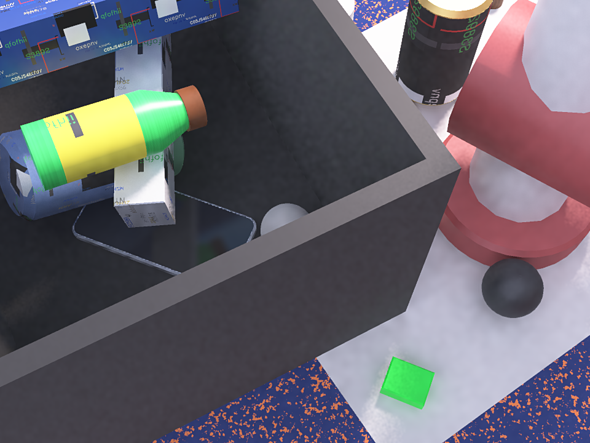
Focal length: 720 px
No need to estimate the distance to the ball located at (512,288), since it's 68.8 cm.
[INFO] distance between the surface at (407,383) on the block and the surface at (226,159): 31.7 cm
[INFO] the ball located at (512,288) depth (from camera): 68.8 cm
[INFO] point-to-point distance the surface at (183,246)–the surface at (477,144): 31.4 cm
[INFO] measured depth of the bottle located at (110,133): 59.8 cm
